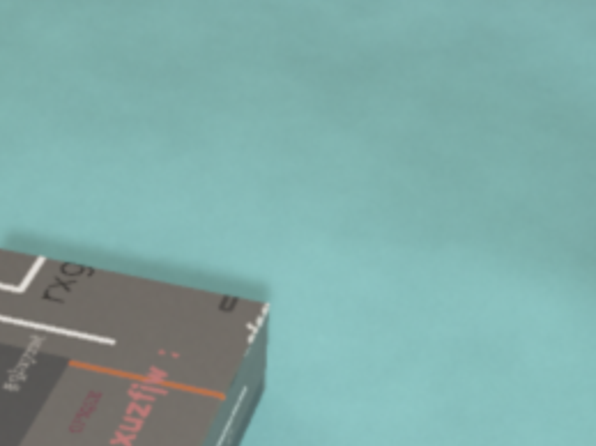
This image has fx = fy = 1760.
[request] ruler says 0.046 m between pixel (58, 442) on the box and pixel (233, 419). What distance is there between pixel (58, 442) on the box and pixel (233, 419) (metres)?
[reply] 0.046 m
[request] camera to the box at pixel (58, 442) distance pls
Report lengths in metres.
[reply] approximately 0.37 m
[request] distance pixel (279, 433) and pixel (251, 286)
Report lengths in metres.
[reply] approximately 0.058 m
